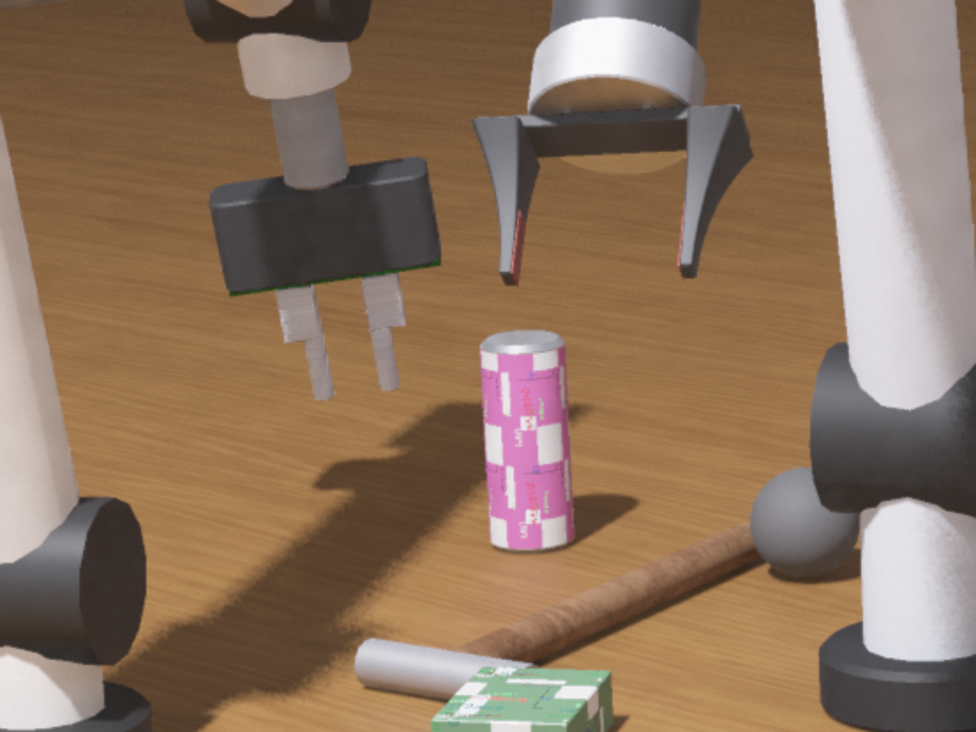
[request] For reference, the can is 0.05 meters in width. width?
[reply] 0.05 meters
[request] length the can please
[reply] 0.13 meters
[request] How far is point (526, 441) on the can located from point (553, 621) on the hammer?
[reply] 0.22 meters
